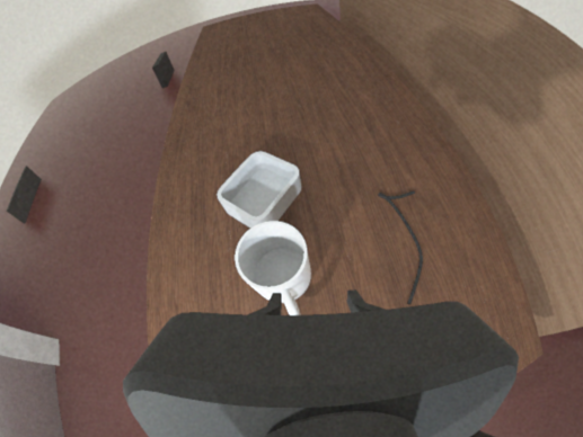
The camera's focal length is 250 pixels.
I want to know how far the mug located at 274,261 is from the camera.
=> It's 36.6 cm away.
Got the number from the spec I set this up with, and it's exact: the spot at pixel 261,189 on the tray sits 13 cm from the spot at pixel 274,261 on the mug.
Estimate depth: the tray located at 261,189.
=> 42.1 cm from the camera.
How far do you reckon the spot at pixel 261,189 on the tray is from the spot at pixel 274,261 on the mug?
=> I get 13 cm.
